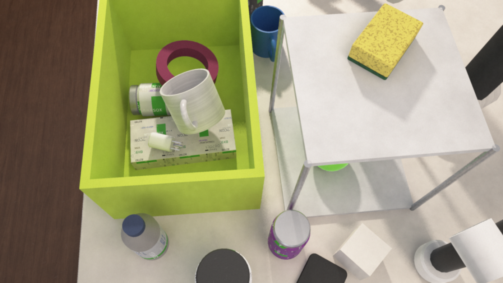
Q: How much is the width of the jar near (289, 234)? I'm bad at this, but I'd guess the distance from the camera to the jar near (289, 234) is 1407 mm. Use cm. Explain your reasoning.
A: Distance from the camera ~ 60.4 cm
Edge pixels: (270, 228), (307, 241)
Size in pixels = sqrt((307 - 270)**2 + (241 - 228)**2) = 39 px
Focal length ~ 410 px
Real size = distance from the camera * size in pixels / focal length = 60.4 * 39 / 410 = 5.7 cm
